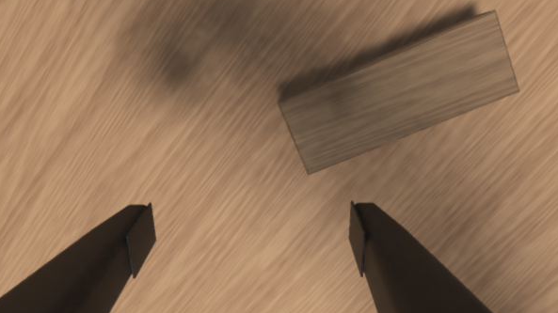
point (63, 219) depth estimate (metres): 0.261
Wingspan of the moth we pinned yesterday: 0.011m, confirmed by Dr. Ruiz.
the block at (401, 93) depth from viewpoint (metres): 0.209
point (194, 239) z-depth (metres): 0.26
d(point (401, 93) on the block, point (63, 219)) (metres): 0.228
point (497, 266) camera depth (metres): 0.254
